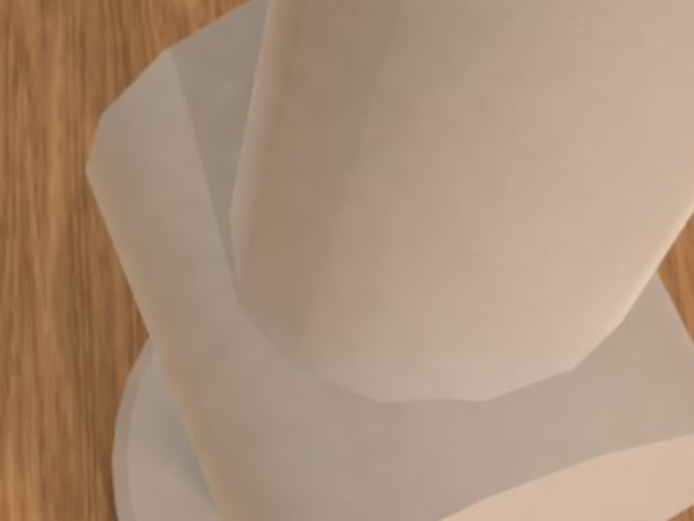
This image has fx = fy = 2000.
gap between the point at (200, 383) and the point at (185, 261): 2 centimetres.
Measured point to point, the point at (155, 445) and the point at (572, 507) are 12 centimetres apart.
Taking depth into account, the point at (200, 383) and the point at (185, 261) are 2 centimetres apart.
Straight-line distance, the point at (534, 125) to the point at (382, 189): 3 centimetres.
